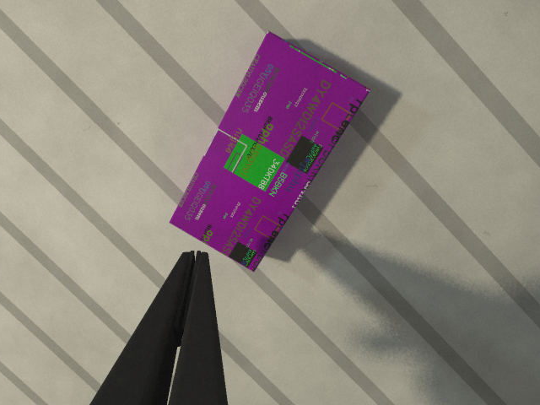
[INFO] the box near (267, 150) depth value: 0.168m
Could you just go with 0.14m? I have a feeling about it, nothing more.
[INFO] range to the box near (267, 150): 0.168m
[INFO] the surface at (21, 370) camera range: 0.248m
